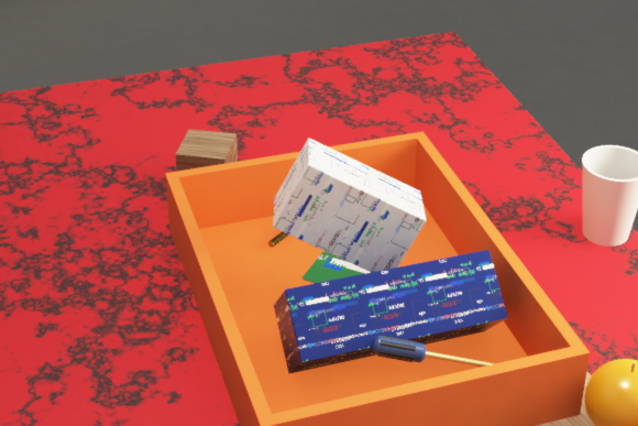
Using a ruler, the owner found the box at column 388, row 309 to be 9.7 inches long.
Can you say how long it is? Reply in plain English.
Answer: You said it's 9.7 inches.
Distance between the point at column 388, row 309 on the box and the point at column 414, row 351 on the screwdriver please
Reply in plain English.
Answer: 2.3 inches
